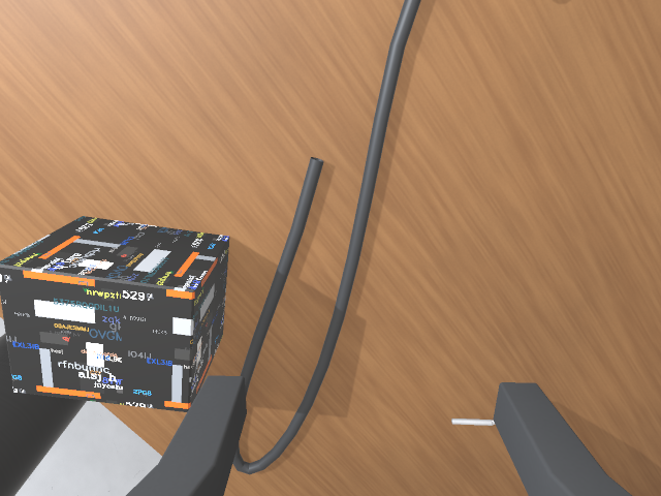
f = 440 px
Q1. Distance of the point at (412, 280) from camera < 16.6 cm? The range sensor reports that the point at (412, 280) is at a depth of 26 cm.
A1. no

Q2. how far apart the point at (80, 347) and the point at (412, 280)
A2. 17.5 cm

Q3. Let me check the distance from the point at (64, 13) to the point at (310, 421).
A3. 27.1 cm

